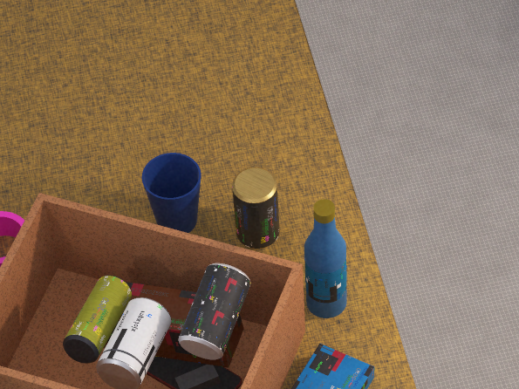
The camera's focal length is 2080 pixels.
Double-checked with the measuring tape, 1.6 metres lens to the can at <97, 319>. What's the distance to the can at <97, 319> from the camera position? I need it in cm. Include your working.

Distance from the camera = 160.0 cm (given)
There's nothing to calculate: the depth is 160.0 cm.
